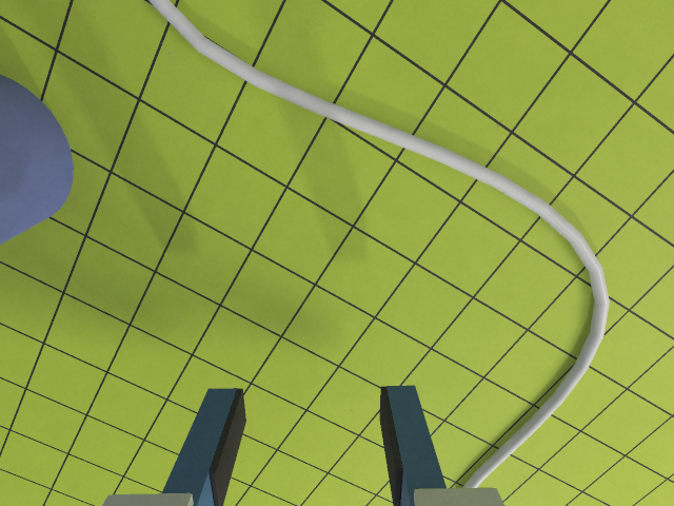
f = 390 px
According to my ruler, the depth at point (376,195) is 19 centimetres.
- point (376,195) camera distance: 19 centimetres
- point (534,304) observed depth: 21 centimetres
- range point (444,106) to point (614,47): 7 centimetres
